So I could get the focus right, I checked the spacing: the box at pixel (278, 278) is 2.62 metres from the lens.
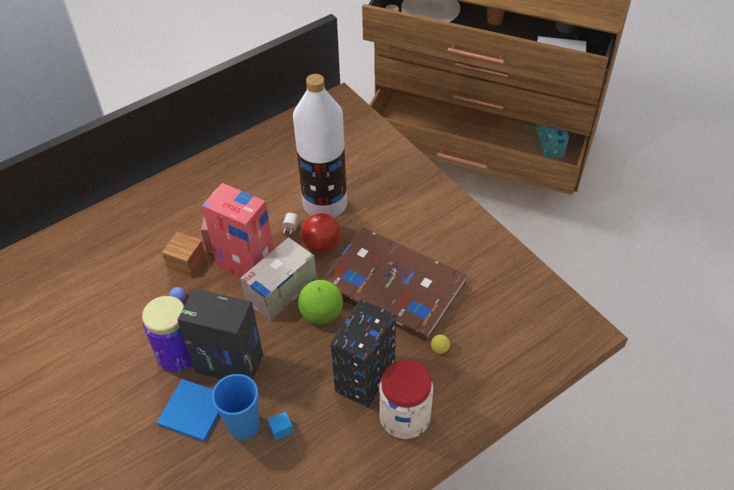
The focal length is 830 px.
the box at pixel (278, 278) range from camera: 2.62 metres
